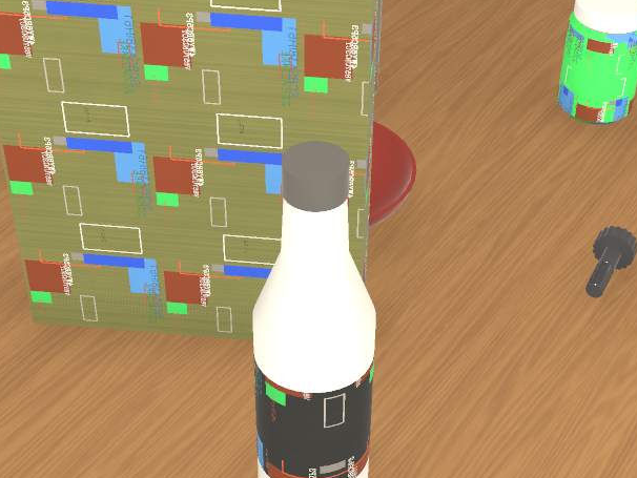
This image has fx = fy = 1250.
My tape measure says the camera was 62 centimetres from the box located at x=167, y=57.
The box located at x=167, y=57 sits 62 centimetres from the camera.
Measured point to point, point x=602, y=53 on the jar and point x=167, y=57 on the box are 37 centimetres apart.
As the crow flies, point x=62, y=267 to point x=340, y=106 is 20 centimetres.
